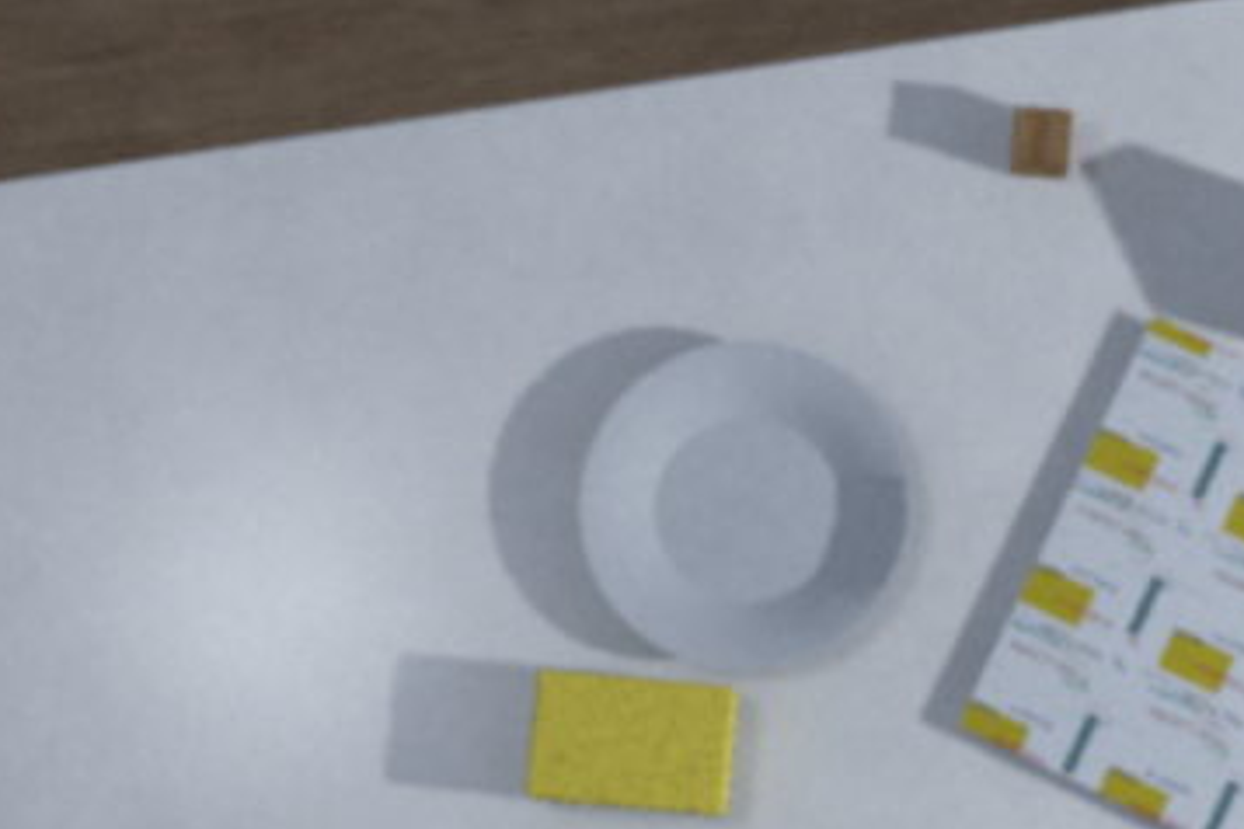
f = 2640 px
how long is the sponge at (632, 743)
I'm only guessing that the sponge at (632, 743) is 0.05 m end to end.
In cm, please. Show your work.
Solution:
Distance from the camera ≈ 135.7 cm
Endpoints: (534, 734), (728, 751)
Size in pixels = sqrt((728 - 534)^2 + (751 - 734)^2) = 195 px
Real size = distance from the camera * size in pixels / focal length = 135.7 * 195 / 2640 = 10.0 cm
